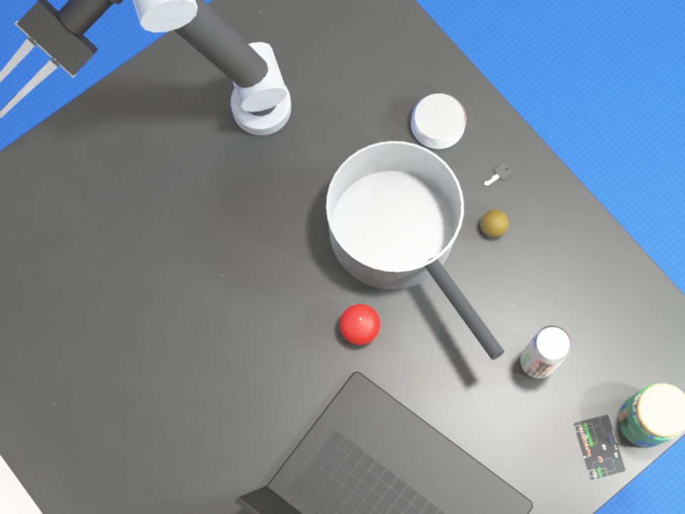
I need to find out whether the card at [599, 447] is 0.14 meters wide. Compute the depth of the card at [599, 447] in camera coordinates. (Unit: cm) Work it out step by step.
Physical size ~ 5.2 cm
Endpoints: (582, 452), (616, 442)
Apparent size = sqrt((616 - 582)**2 + (452 - 442)**2) = 35 px
Focal length ~ 1160 px
Depth = focal length * physical size / apparent size = 1160 * 5.2 / 35 = 172.3 cm
